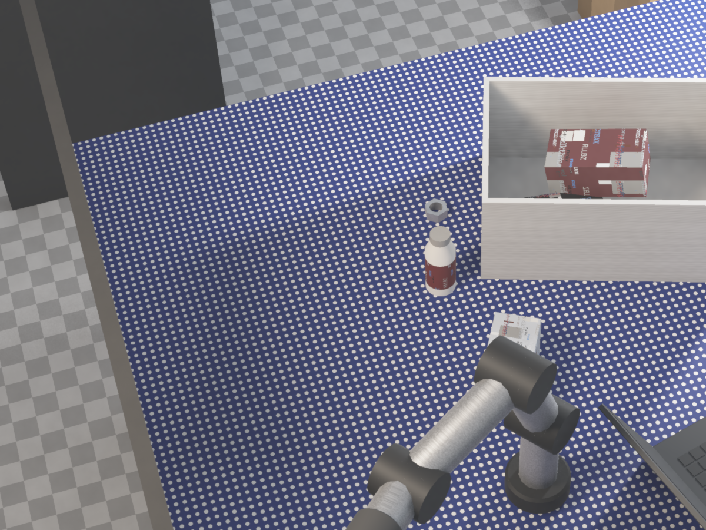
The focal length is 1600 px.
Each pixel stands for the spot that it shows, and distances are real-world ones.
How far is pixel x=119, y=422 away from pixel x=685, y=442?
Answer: 1.39 meters.
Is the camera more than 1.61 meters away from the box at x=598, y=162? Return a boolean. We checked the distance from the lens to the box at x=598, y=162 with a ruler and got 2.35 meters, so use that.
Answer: True.
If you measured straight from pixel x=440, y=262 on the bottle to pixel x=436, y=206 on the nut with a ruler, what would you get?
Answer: 0.19 meters.
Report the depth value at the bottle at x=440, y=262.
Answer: 2.33 meters.
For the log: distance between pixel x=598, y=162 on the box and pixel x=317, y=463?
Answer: 0.61 meters.
